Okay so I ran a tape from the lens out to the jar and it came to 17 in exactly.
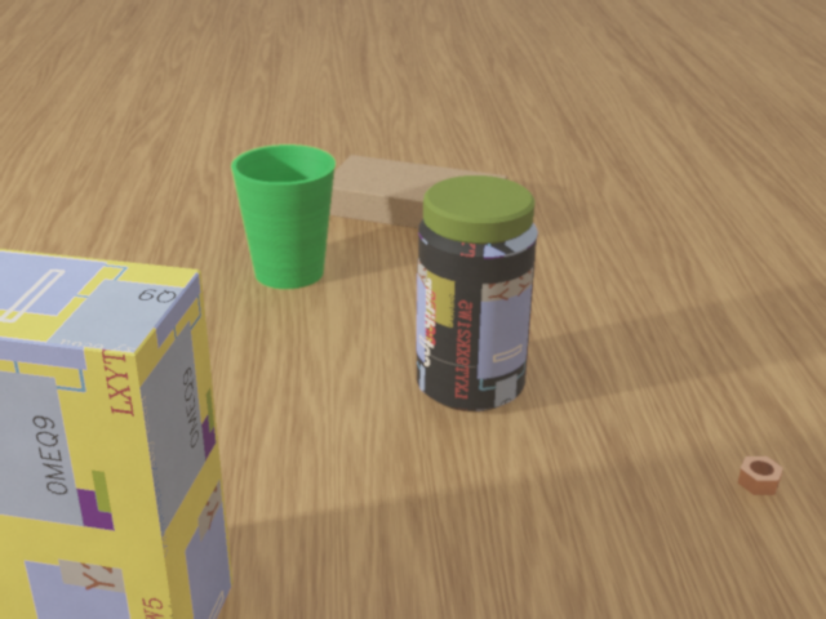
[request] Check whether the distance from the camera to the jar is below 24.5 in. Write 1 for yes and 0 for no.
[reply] 1
